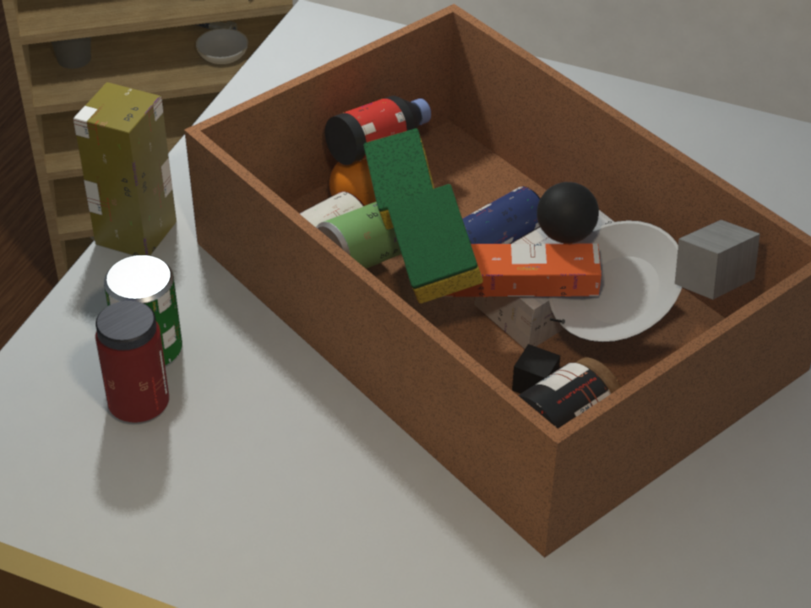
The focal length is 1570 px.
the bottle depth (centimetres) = 182
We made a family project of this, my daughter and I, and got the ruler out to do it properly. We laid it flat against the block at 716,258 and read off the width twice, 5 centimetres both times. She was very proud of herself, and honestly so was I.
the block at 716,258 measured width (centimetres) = 5
